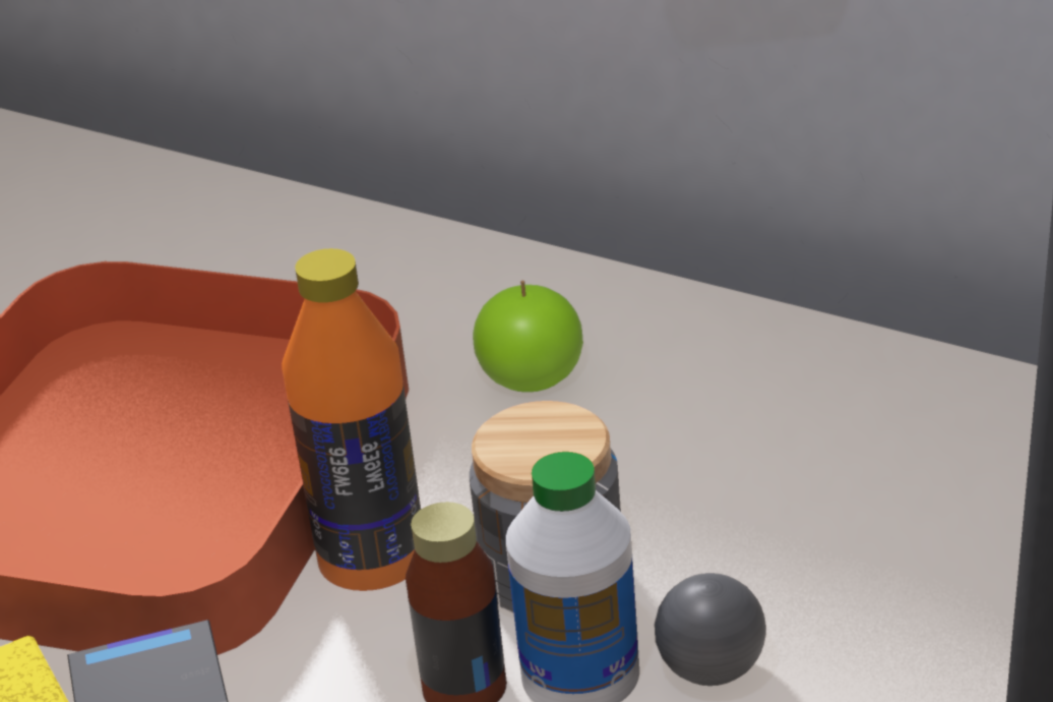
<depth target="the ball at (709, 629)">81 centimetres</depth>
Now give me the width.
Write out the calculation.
Distance ≈ 81.0 cm (your figure)
Edge pixels: (655, 629), (765, 629)
Size in the image = 765 - 655 = 110 px
Focal length ≈ 2070 px
Actual size = distance · size in the image / focal length = 81.0 · 110 / 2070 = 4.3 cm
